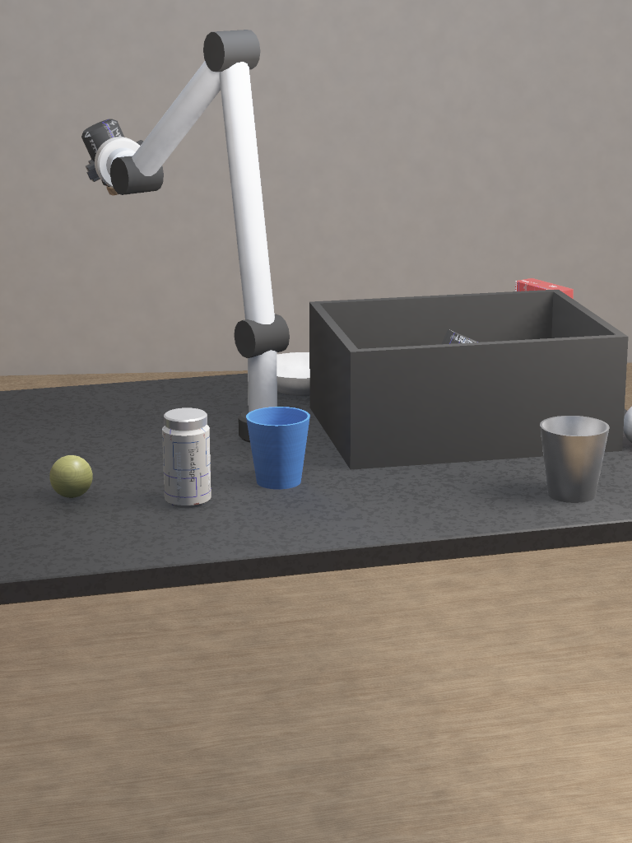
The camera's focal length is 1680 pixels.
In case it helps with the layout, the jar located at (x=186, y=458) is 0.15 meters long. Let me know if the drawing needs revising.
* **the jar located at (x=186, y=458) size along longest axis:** 0.15 meters
